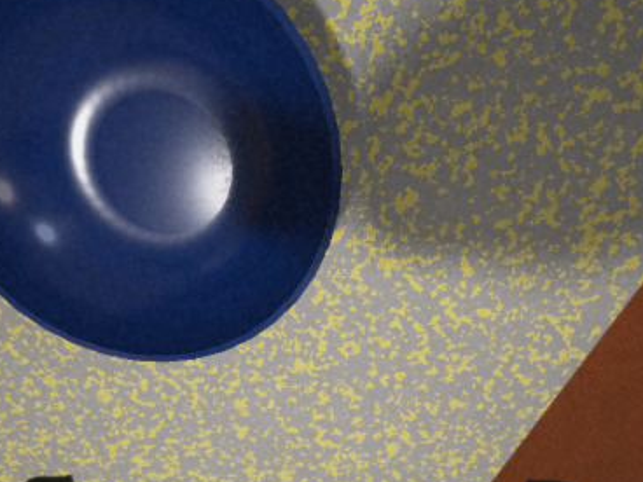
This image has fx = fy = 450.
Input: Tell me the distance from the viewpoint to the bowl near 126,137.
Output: 0.185 meters
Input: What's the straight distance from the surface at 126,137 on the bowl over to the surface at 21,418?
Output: 0.167 meters
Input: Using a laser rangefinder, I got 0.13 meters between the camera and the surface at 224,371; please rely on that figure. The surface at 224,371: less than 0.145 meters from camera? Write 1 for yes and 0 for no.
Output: 1
